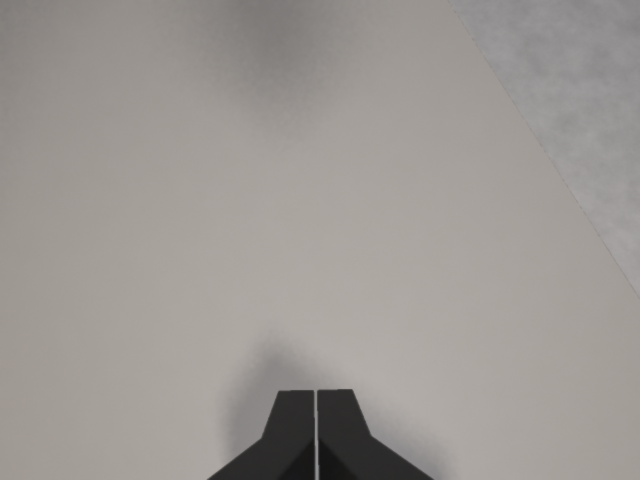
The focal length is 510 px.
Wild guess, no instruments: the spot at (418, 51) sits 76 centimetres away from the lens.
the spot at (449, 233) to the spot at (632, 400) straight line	12.9 centimetres.
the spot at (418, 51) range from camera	36.2 centimetres.
